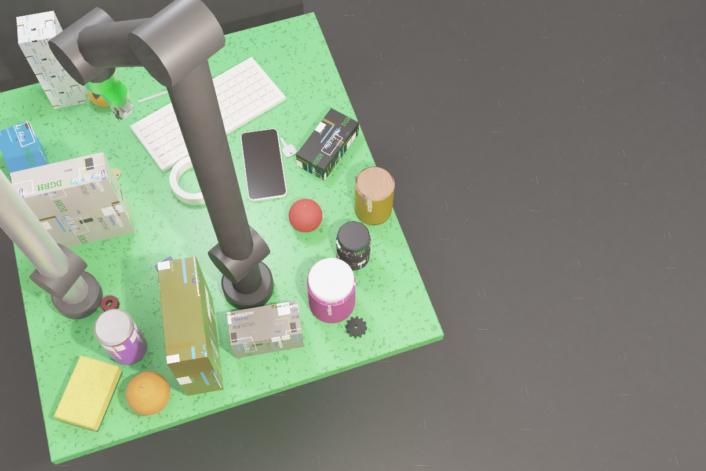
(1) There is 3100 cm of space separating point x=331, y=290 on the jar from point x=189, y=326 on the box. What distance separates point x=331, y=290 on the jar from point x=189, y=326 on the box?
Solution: It looks closer to 25.6 cm, so I'd double-check that 3100 cm.
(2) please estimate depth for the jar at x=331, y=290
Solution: 144.2 cm.
